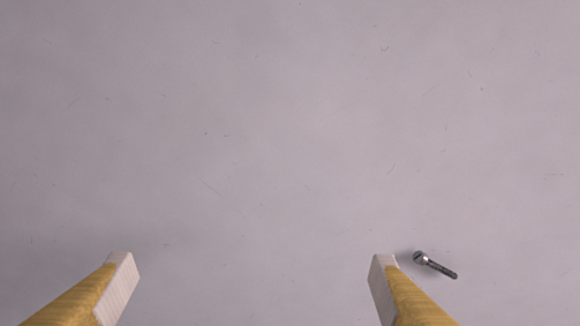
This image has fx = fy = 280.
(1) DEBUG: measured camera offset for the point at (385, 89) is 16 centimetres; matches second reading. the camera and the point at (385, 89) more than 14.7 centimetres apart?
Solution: Yes
